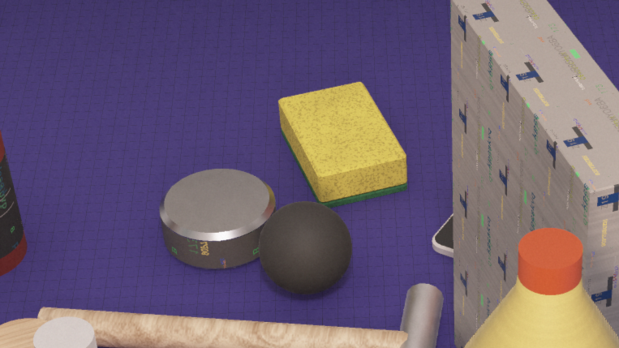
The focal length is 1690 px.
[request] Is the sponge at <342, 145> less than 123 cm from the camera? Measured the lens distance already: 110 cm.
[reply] Yes
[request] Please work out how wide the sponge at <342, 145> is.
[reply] Approximately 7 cm
